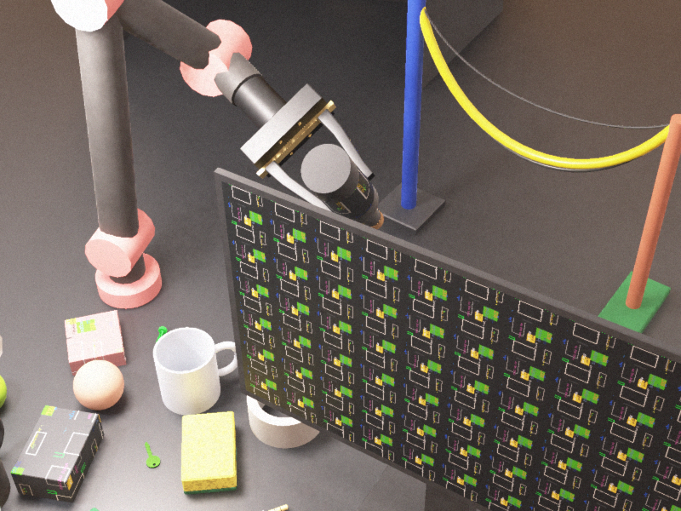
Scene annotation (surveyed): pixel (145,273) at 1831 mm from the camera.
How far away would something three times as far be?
5493 mm
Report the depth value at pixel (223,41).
1633 mm
